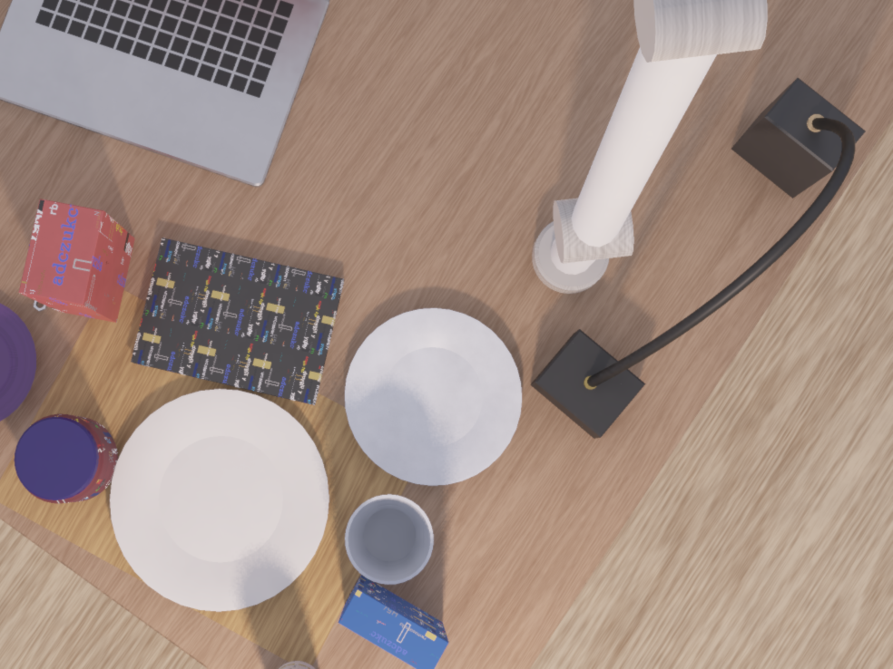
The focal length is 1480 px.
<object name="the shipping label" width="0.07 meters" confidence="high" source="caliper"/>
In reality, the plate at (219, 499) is 0.23 meters wide.
